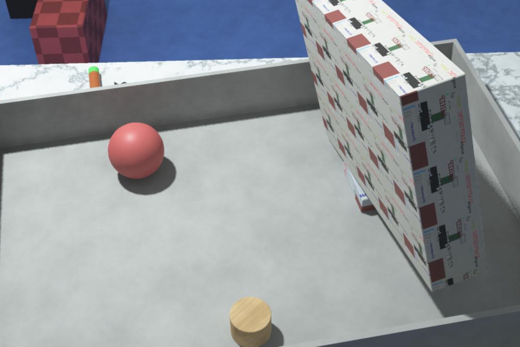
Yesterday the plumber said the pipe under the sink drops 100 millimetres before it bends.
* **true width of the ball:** 65 millimetres
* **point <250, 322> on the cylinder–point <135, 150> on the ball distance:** 251 millimetres
